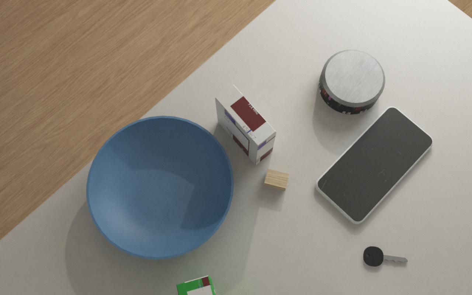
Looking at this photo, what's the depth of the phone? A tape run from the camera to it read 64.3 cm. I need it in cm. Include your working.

Depth = 64.3 cm (given)
No estimate is needed, so the answer is 64.3 cm.
